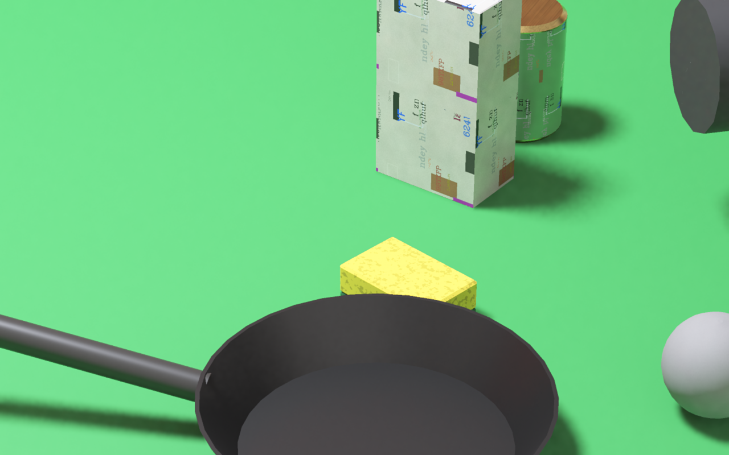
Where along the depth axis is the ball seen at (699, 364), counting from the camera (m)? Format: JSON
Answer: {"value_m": 1.34}
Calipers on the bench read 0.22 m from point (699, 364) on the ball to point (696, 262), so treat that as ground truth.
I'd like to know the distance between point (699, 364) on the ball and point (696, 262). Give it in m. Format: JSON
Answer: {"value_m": 0.22}
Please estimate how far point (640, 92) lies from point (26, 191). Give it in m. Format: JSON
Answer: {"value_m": 0.55}
